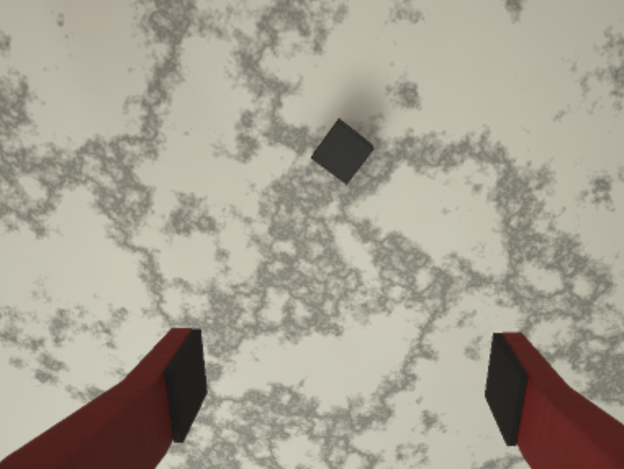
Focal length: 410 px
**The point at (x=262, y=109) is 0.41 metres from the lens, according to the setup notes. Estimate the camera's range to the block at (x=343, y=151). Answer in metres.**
0.374

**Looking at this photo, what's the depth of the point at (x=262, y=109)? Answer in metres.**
0.41

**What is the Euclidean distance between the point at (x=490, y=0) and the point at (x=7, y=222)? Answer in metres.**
0.54

